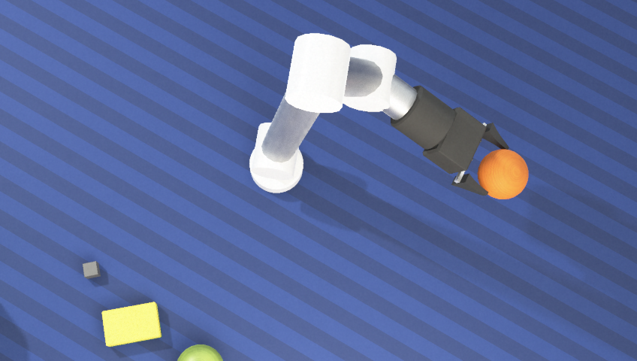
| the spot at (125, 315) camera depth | 150 cm |
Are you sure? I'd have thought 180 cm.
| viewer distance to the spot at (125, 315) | 150 cm |
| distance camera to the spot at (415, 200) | 159 cm |
